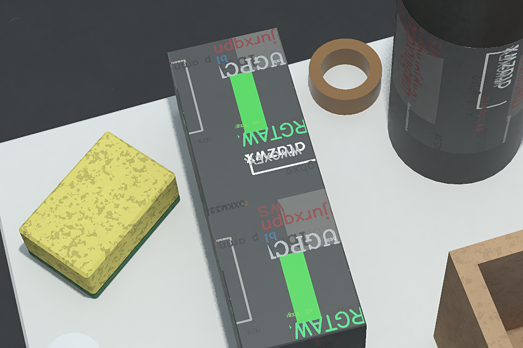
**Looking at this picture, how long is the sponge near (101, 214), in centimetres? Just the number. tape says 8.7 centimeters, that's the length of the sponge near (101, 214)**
8.7

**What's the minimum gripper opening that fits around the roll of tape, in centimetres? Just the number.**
4.5

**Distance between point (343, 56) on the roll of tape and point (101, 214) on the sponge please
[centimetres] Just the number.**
18.9

